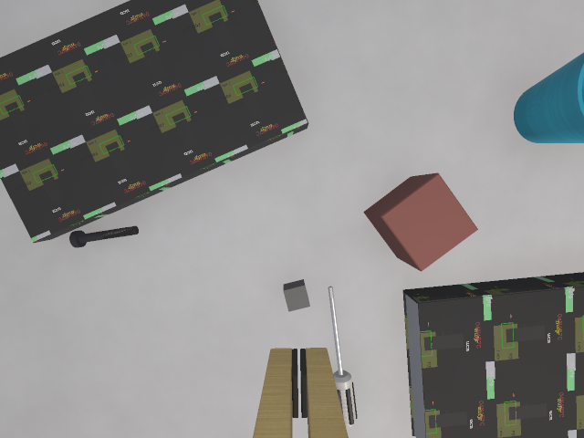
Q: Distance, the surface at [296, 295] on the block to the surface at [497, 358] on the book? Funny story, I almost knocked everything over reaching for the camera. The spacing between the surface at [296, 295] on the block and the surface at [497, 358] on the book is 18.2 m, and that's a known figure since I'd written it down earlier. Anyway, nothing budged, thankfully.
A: 18.2 m can't be right. It looks like about 18.2 cm.
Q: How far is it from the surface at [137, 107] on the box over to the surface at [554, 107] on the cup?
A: approximately 32.6 cm
